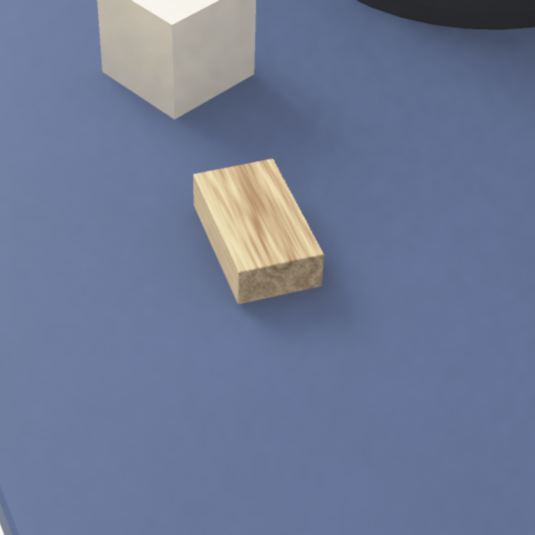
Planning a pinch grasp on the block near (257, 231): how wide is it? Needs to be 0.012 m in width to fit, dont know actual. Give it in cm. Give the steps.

Distance from the camera ~ 54.4 cm
Endpoints: (214, 249), (300, 211)
Apparent size = sqrt((300 - 214)**2 + (249 - 211)**2) = 94 px
Focal length ~ 1330 px
Physical size = distance from the camera * apparent size / focal length = 54.4 * 94 / 1330 = 3.8 cm
